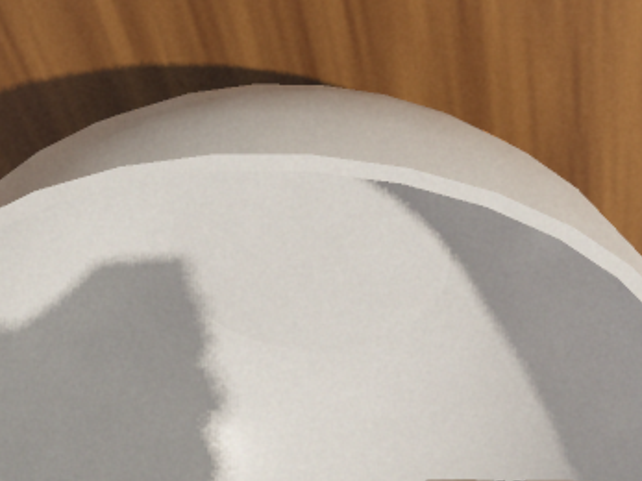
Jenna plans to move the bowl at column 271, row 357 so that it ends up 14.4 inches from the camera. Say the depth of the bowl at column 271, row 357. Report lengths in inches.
10.5 inches.
